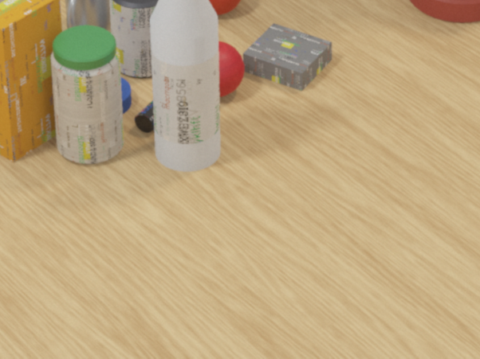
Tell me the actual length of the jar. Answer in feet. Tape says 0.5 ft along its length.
0.5

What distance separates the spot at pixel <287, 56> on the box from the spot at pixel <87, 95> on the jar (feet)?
0.9

